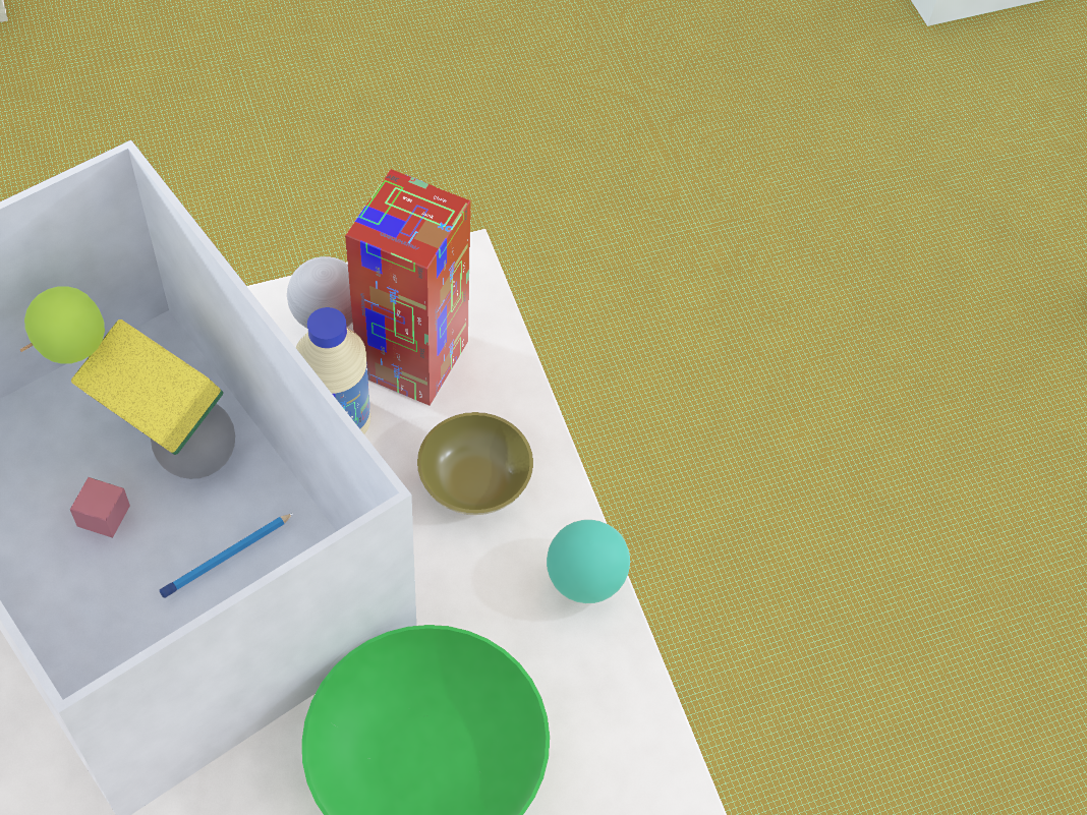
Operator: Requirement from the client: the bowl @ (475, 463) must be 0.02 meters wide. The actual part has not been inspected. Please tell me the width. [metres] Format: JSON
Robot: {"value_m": 0.1}
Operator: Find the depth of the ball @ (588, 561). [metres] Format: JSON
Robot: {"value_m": 1.24}
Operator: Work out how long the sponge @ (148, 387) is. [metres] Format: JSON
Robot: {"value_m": 0.1}
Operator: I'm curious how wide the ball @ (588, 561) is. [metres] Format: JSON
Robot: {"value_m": 0.06}
